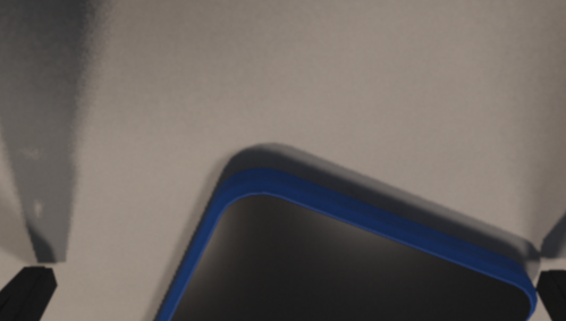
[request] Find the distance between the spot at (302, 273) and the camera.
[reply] 11.8 cm.
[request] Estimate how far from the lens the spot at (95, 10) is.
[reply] I'd estimate 9.8 cm.
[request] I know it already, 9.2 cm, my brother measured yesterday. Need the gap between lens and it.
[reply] It's 9.2 cm away.
